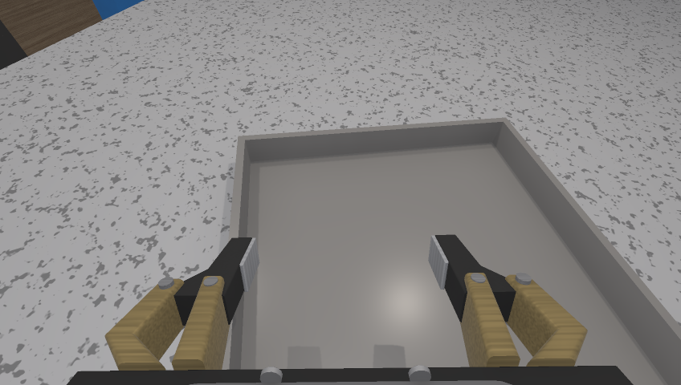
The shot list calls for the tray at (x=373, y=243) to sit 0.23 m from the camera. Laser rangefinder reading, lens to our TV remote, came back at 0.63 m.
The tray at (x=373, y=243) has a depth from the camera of 0.204 m.
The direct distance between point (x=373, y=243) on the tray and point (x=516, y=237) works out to 0.1 m.
